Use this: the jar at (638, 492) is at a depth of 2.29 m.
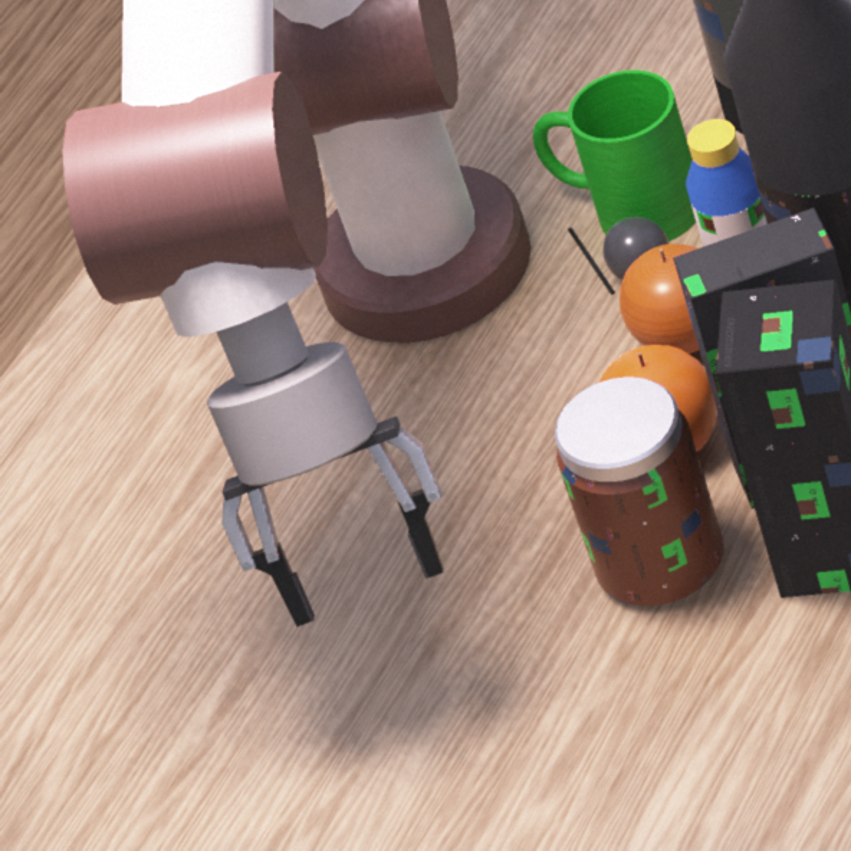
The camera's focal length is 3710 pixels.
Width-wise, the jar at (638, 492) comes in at 0.08 m.
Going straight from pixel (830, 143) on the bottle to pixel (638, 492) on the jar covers 0.25 m.
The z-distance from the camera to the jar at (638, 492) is 2.29 m.
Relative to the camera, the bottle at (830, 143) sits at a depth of 2.33 m.
